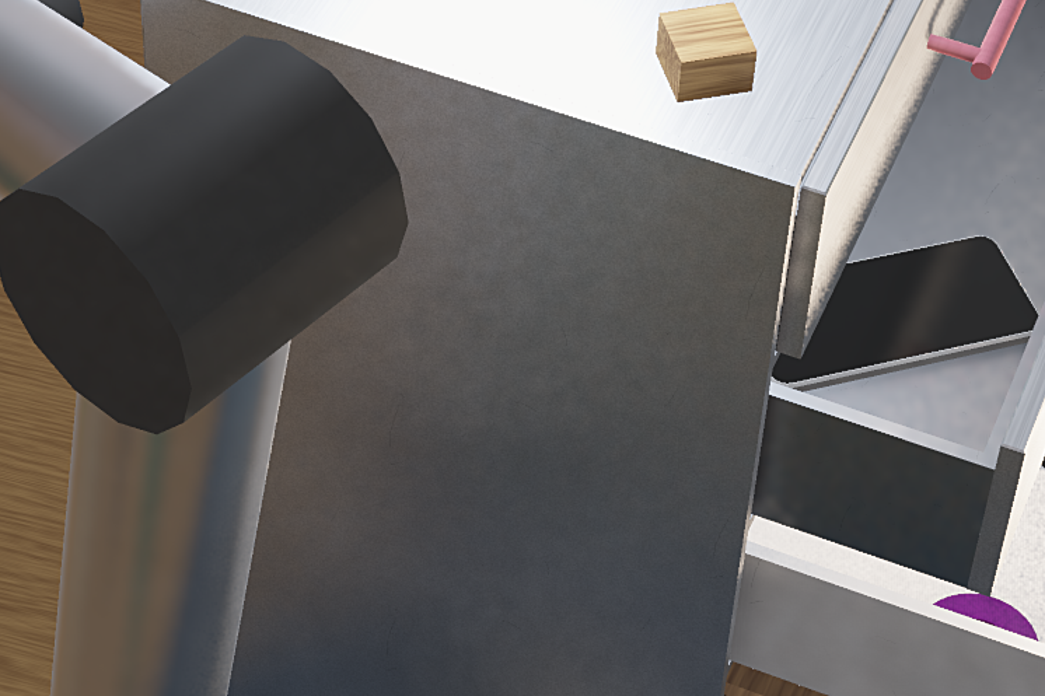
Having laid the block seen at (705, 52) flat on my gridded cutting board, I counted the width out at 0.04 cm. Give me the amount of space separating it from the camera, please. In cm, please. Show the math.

0.04 cm can't be right, so I'll go by the picture.
True size ≈ 4.3 cm
Edges: (659, 59), (752, 44)
Size in the image = √((752 - 659)² + (59 - 44)²) = 94 px
Focal length ≈ 2940 px
Depth = focal length × true size / size in the image = 2940 × 4.3 / 94 = 134.5 cm
